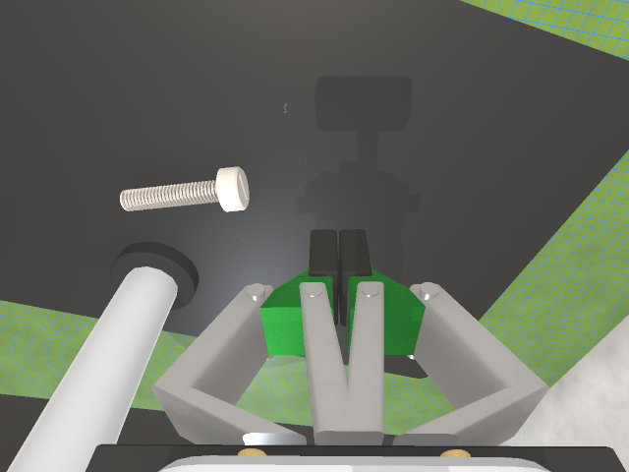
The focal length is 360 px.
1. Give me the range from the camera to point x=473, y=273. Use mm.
Measured from the camera, point x=473, y=273 is 391 mm away.
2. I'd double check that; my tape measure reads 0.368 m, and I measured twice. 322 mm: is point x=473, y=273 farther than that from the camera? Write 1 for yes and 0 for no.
1
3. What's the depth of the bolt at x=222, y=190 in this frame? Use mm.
The range from the camera to the bolt at x=222, y=190 is 277 mm.
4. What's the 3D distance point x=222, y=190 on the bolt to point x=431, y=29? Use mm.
Between point x=222, y=190 on the bolt and point x=431, y=29, the distance is 184 mm.
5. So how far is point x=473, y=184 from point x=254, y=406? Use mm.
Measured in 3D, the distance from point x=473, y=184 to point x=254, y=406 is 457 mm.
